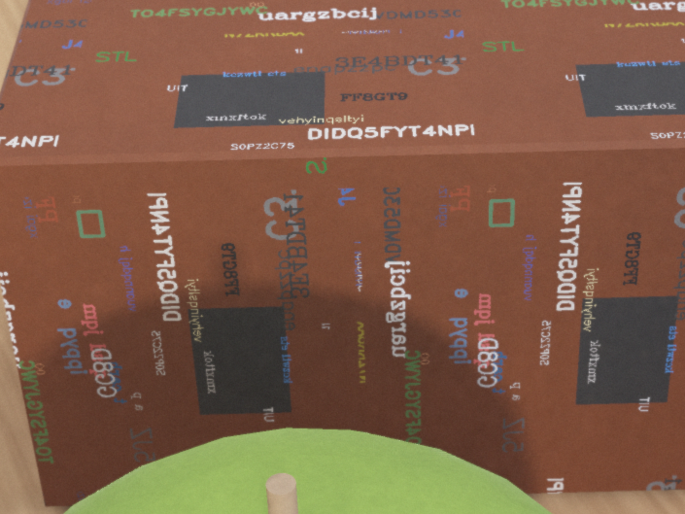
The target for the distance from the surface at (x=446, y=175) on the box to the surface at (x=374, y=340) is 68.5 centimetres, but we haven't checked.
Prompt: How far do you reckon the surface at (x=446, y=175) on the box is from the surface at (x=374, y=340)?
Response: 2.9 centimetres.

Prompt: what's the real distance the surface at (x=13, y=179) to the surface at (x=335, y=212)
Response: 4.1 centimetres.

